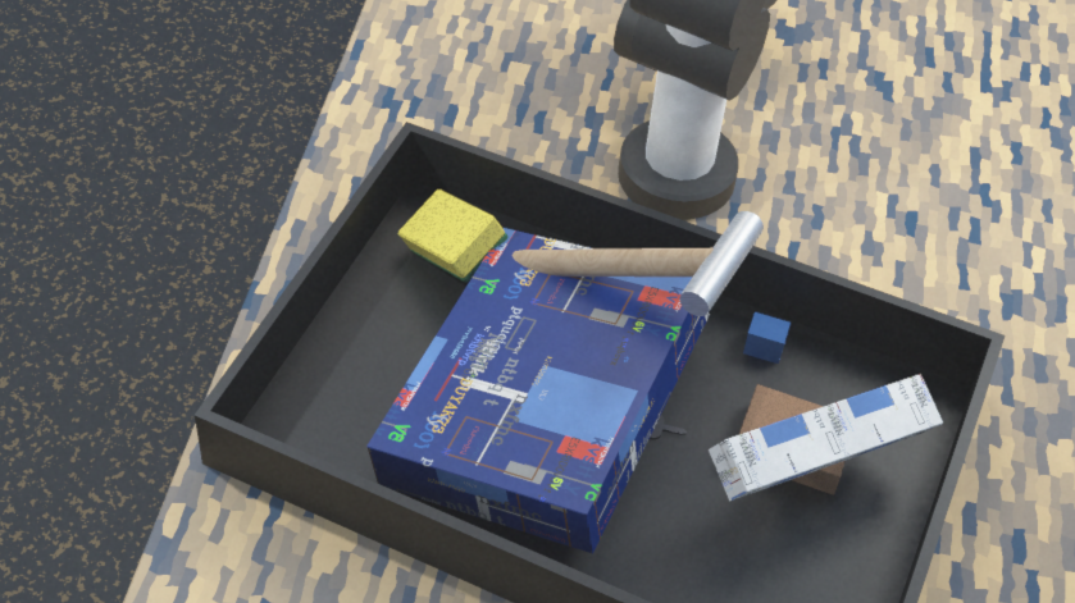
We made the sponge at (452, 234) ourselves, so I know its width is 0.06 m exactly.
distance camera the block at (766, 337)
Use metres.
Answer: approximately 1.35 m
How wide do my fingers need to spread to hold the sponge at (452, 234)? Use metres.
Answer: 0.06 m
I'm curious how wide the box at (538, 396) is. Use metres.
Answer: approximately 0.19 m
